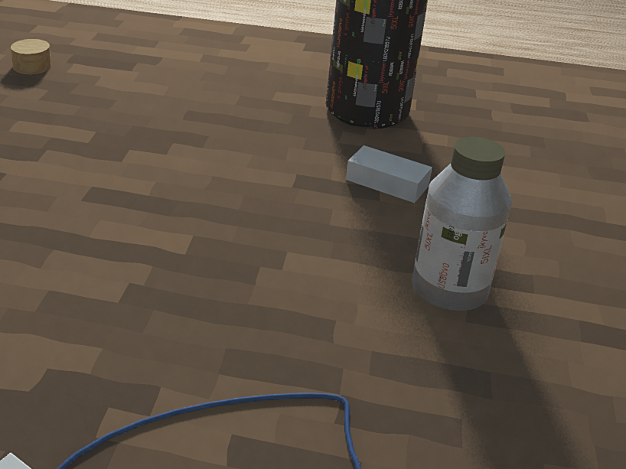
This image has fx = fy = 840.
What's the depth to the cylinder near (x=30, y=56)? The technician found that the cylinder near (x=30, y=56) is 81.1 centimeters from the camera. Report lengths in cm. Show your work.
Distance from the camera = 81.1 cm (your figure)
There's nothing to calculate: the depth is 81.1 cm.
